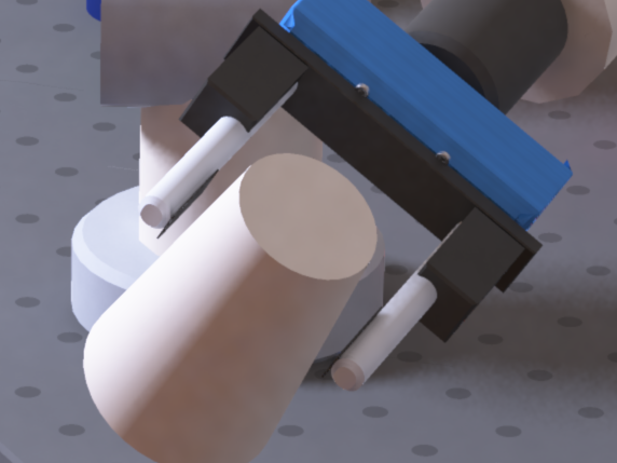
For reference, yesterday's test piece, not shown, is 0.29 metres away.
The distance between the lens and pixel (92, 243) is 2.05 metres.
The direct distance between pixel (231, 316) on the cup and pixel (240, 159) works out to 0.45 metres.
